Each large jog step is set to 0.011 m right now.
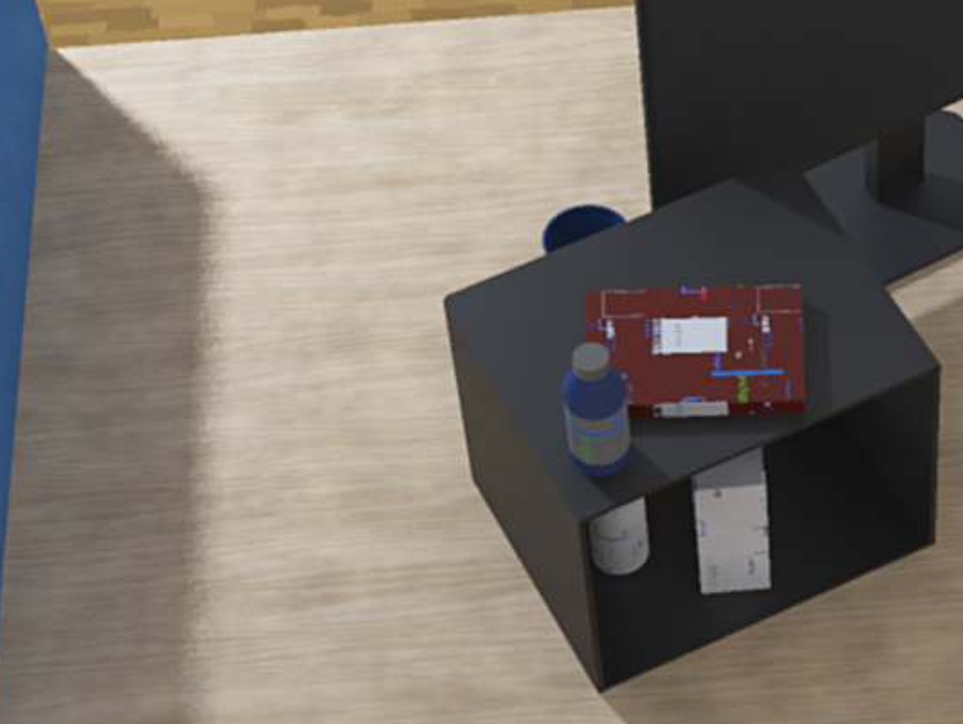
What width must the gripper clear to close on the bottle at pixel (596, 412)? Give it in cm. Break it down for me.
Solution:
Distance ≈ 266.3 cm
Edge pixels: (567, 412), (626, 406)
Size in pixels = √((626 - 567)² + (412 - 406)²) = 59 px
Focal length ≈ 3220 px
Actual size = distance · size in pixels / focal length = 266.3 · 59 / 3220 = 4.9 cm
